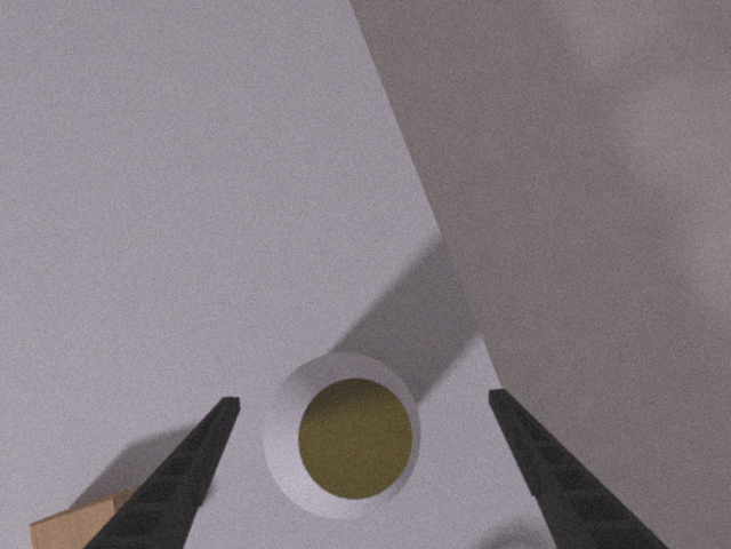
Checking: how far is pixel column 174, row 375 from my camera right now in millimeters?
246
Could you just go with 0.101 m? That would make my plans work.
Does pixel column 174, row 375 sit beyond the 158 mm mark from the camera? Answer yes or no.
yes
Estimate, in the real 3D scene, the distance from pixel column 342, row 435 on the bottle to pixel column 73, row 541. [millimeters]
148
